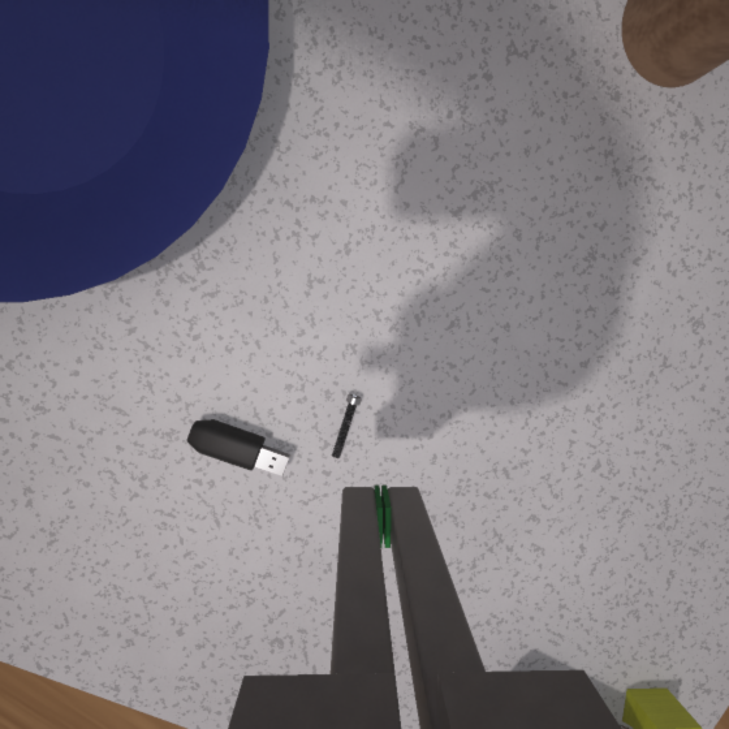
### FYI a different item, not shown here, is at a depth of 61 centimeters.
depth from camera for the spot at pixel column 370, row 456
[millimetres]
173

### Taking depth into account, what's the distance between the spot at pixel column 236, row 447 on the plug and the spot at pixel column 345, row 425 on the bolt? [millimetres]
44

